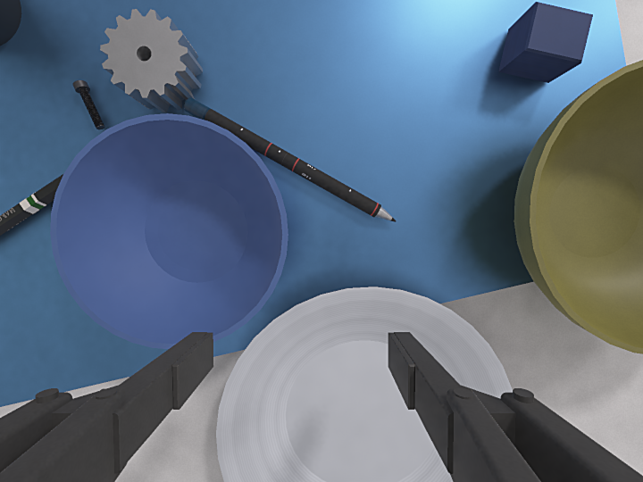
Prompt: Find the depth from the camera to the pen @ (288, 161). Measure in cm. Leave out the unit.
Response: 18.9

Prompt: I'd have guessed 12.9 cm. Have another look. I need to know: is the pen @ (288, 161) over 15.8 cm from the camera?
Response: yes

